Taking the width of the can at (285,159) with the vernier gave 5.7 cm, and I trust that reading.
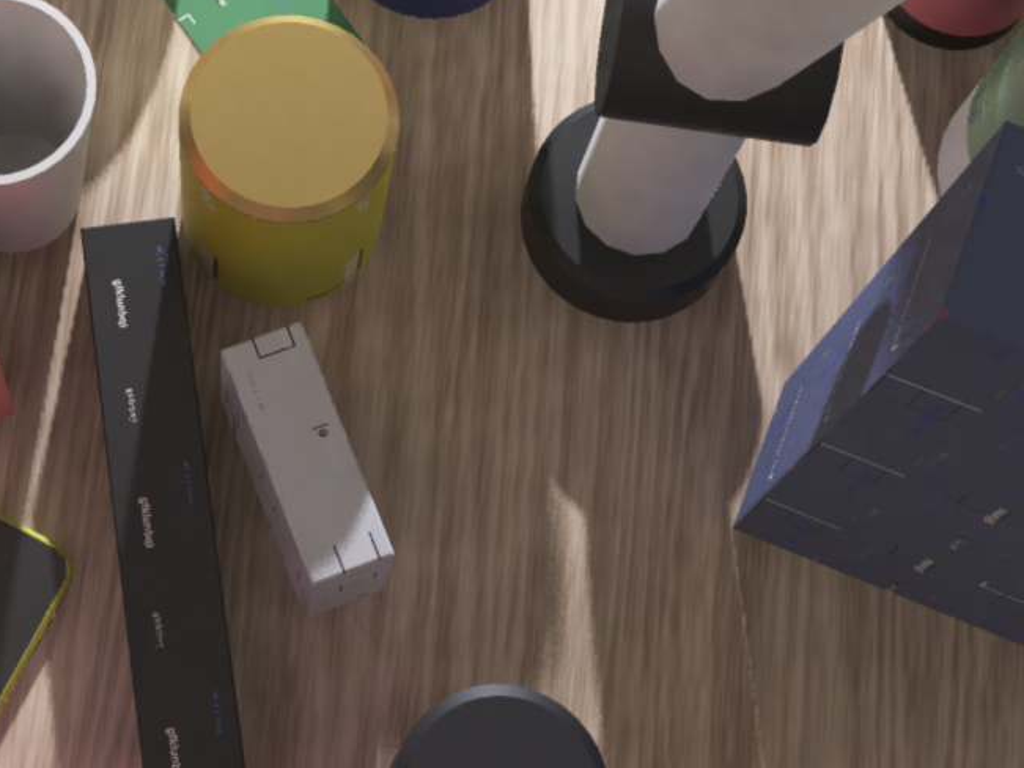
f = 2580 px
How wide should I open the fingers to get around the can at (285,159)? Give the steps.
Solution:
Actual span = 5.7 cm, as given
Answer: 5.7 cm
